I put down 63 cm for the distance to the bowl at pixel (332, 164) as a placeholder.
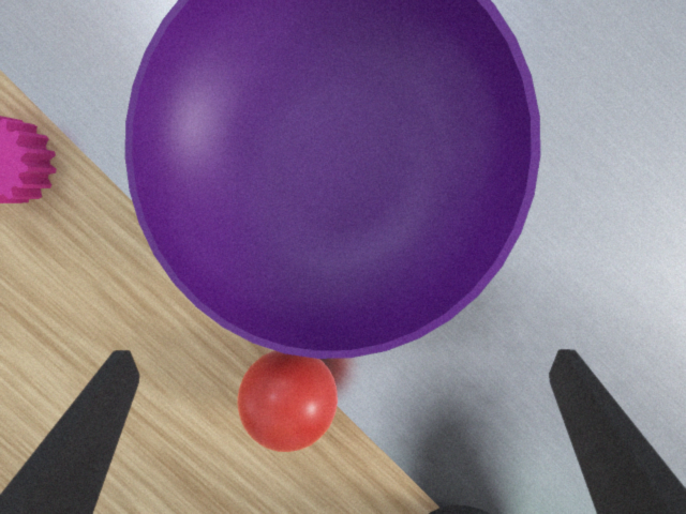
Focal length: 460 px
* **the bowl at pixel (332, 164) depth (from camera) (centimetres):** 20
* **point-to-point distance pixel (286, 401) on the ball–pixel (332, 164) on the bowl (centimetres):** 10
